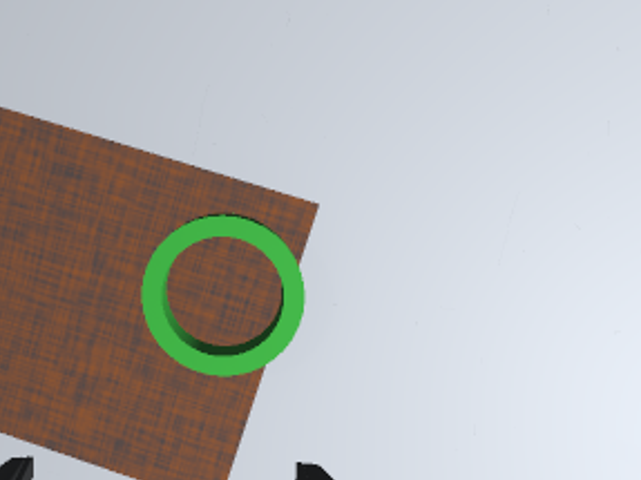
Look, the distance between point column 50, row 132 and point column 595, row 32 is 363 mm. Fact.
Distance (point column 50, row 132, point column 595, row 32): 363 mm
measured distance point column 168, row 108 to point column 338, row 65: 117 mm
